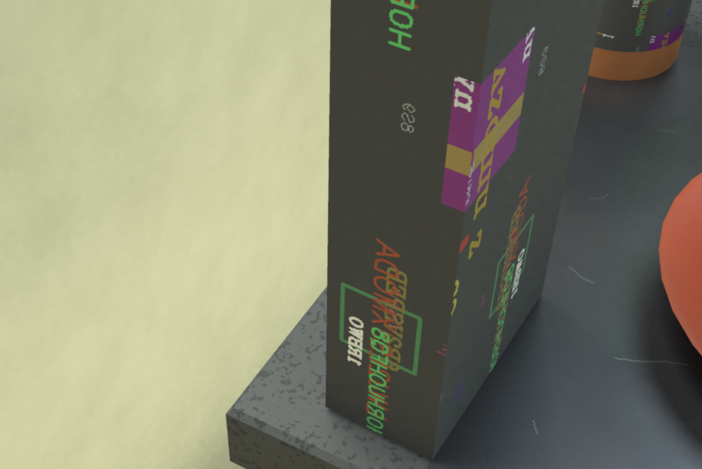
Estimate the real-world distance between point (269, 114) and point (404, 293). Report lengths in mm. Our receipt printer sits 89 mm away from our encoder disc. Approximately 632 millimeters.
